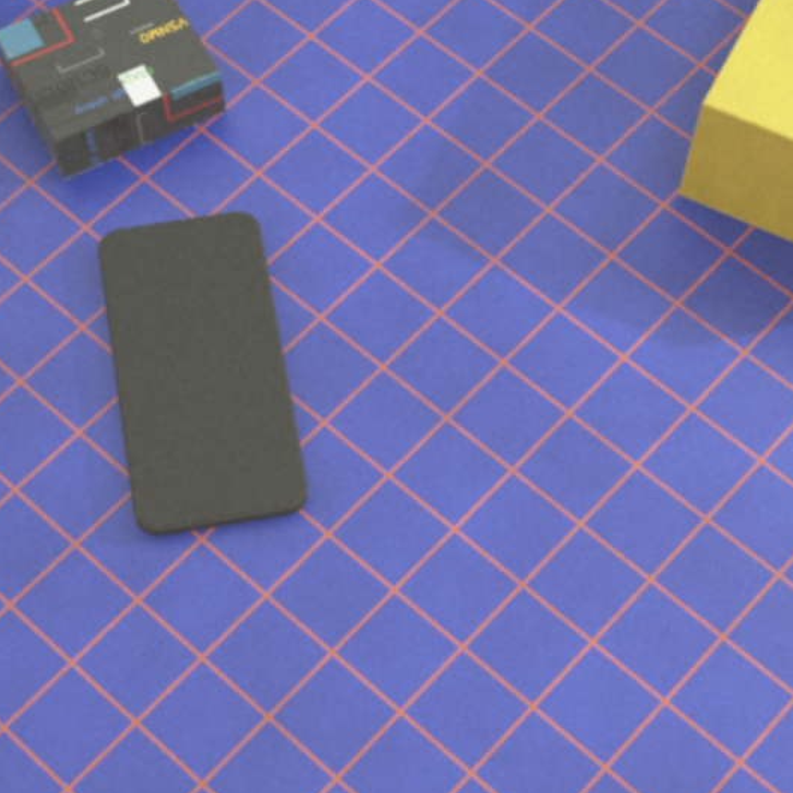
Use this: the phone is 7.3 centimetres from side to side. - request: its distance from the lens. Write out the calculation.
True size = 7.3 cm (as stated)
Edges: (116, 386), (283, 359)
Apparent size = √((283 − 116)² + (386 − 359)²) = 169 px
Focal length ≈ 1740 px
Depth = focal length × true size / apparent size = 1740 × 7.3 / 169 = 75.2 cm
